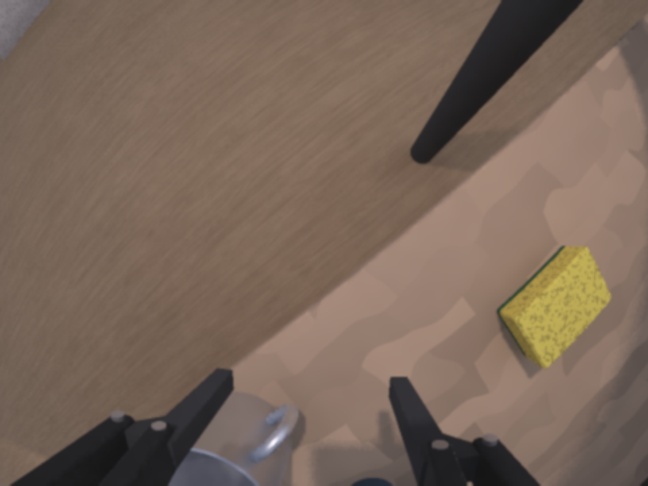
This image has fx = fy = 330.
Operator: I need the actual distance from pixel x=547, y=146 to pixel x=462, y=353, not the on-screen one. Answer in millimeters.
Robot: 201 mm or so.
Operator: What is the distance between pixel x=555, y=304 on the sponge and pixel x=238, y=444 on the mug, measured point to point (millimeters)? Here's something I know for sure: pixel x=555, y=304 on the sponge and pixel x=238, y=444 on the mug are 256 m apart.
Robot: I think there's been a mix-up: it looks like 256 mm, not 256 m.
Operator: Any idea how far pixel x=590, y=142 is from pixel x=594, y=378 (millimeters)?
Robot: That's roughly 242 mm.
